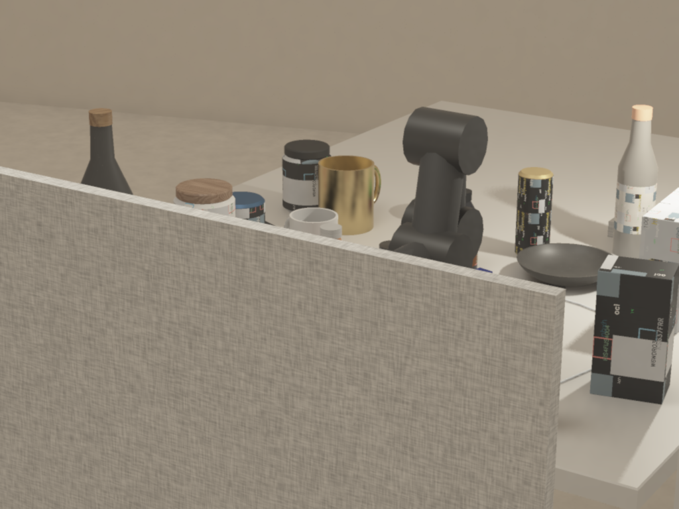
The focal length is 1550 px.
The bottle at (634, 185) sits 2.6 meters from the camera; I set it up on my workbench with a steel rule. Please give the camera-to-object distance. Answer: 2.6 meters
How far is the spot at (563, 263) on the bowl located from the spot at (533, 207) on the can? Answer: 0.11 meters
